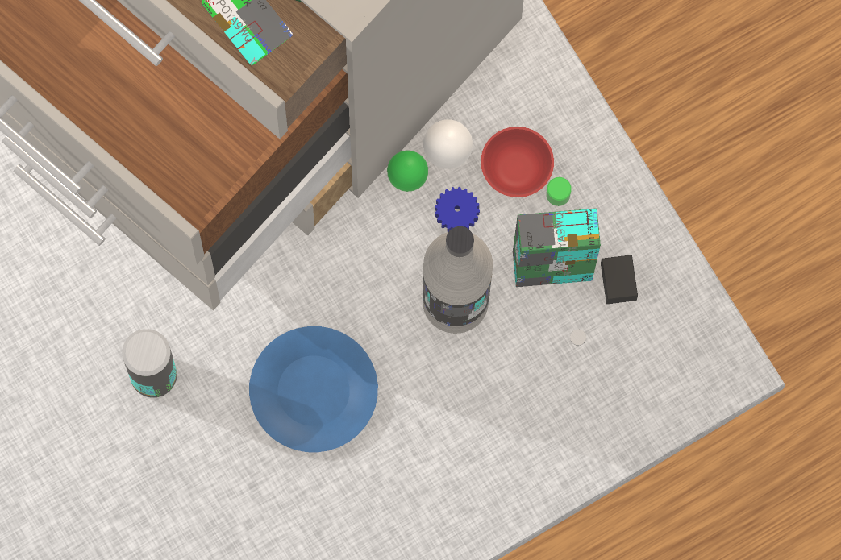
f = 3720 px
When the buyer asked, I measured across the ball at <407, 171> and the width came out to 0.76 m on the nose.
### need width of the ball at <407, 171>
That 0.76 m doesn't fit this picture. I'd estimate 0.05 m.

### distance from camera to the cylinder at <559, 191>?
4.25 m

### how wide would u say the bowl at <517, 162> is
0.08 m

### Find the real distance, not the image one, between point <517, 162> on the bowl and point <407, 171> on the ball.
0.14 m

